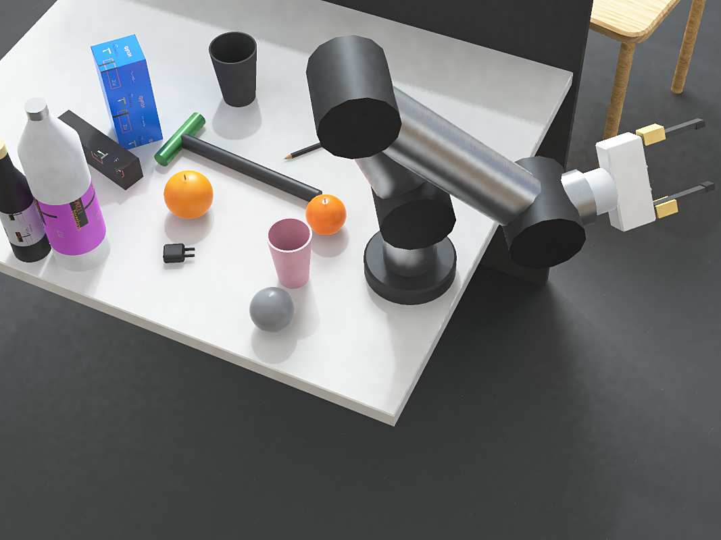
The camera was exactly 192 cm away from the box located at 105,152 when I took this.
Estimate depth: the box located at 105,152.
192 cm

